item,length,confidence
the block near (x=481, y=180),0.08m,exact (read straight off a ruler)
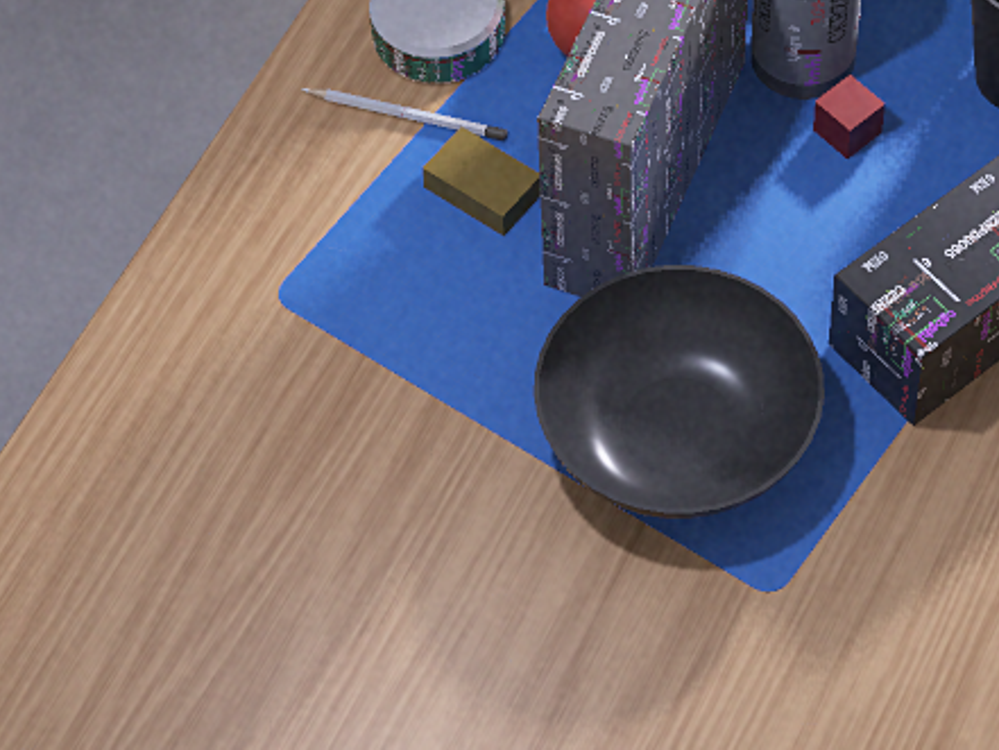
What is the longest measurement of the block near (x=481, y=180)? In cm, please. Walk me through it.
True size = 8.0 cm (as stated)
So the length is 8.0 cm.
